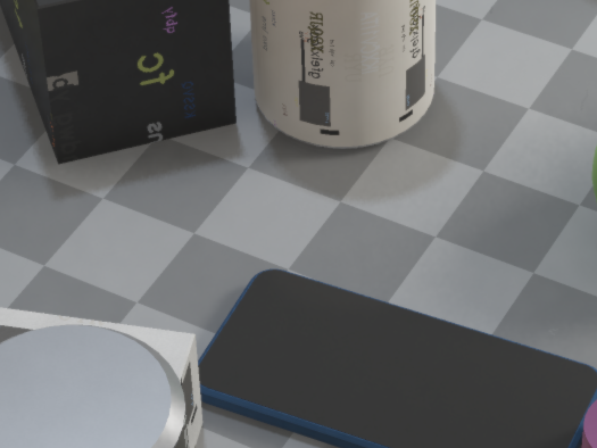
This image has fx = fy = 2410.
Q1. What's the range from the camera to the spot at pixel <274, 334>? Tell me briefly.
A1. 891mm.

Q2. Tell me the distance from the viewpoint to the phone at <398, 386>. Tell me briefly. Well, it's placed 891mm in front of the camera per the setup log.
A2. The depth is 891mm.

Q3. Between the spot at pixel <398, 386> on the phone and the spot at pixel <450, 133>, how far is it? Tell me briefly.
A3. Straight line: 149mm.

